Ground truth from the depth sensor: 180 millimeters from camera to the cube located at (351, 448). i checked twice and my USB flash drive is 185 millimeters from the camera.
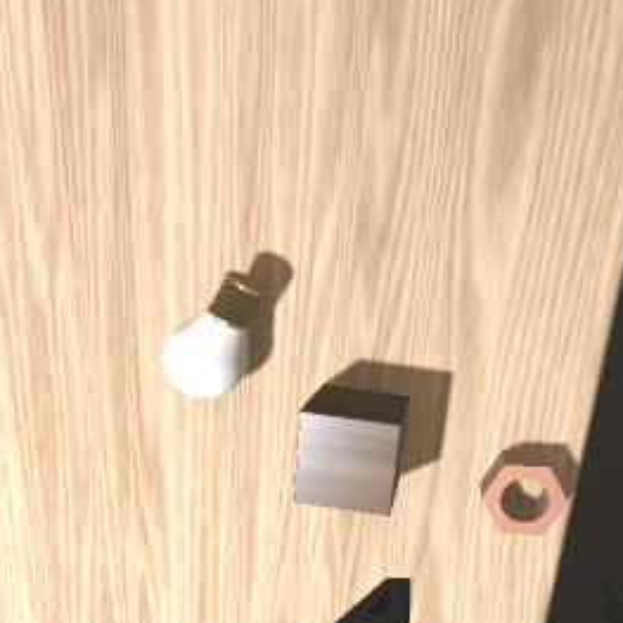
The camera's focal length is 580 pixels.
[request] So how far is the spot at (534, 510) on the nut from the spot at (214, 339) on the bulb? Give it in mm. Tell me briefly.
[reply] Straight line: 126 millimeters.
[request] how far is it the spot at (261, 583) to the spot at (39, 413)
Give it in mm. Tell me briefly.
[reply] 108 millimeters
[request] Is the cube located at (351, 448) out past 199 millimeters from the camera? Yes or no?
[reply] No
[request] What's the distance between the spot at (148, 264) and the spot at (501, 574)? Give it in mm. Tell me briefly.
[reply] 174 millimeters
